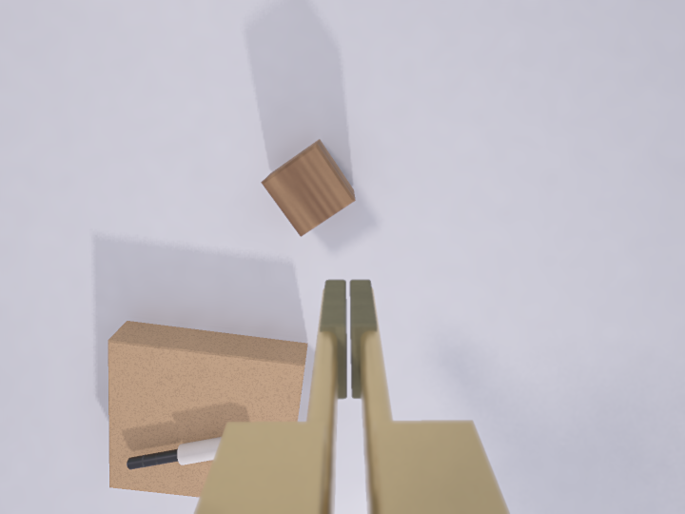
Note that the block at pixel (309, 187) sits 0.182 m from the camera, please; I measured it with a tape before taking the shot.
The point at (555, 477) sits 0.256 m from the camera.
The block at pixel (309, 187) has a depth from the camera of 0.182 m.
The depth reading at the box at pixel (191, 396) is 0.216 m.
